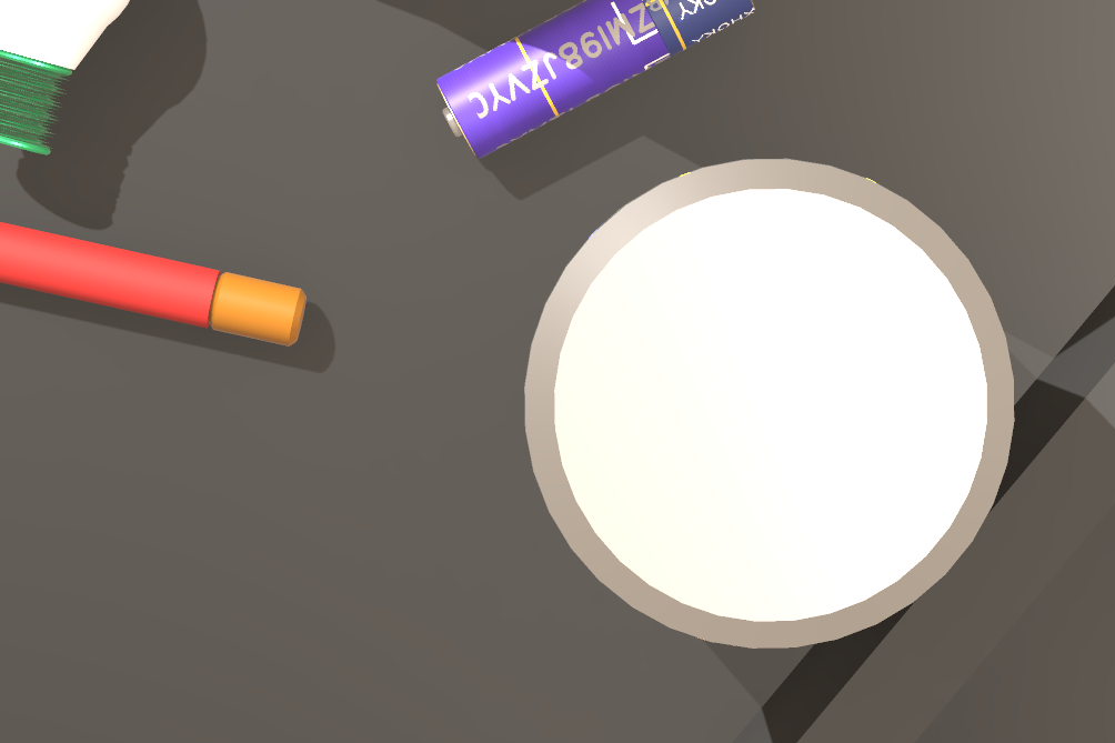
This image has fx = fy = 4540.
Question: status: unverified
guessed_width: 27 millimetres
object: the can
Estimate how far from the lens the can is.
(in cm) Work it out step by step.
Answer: Actual span ≈ 6.6 cm
Edges: (524, 403), (1013, 403)
Span in pixels = 1013 - 524 = 489 px
Distance from the camera = focal length · actual span / span in pixels = 4540 · 6.6 / 489 = 61.3 cm
